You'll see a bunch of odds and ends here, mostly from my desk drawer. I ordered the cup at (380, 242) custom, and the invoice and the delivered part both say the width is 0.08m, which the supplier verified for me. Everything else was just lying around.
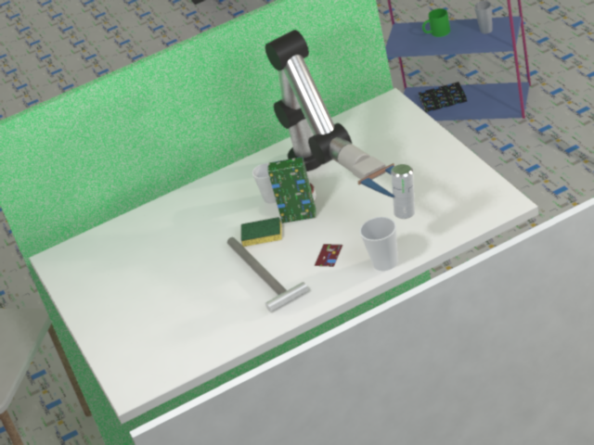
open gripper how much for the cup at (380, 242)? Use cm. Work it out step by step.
Physical size = 8.0 cm (given)
Answer: 8.0 cm
